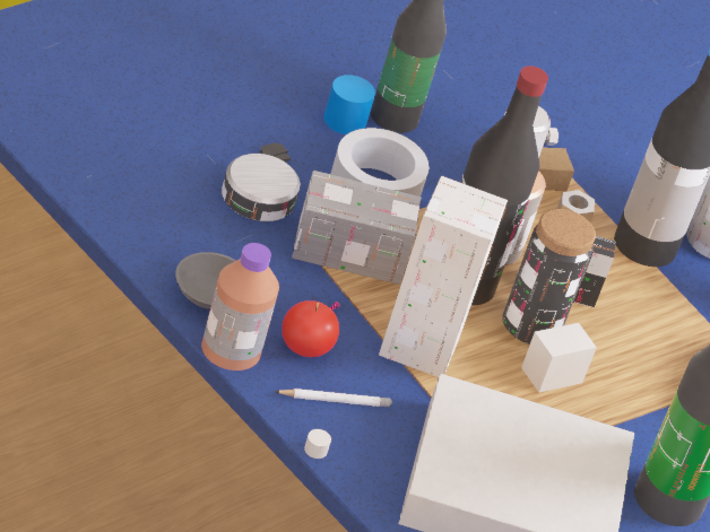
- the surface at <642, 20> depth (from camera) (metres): 3.34
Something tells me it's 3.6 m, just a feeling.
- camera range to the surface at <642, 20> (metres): 3.34
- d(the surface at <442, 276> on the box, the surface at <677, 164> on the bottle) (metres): 0.36
